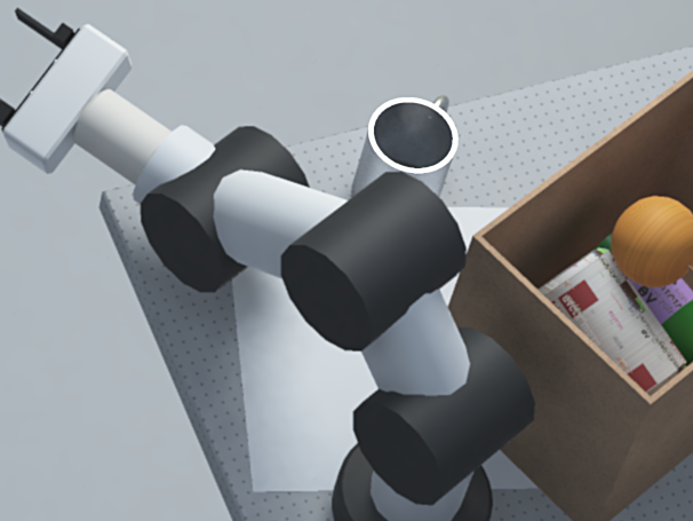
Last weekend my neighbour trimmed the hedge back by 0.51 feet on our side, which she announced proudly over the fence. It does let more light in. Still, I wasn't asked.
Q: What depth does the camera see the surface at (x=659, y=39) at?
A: 14.3 feet
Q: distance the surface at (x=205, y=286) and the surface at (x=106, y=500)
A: 2.8 feet
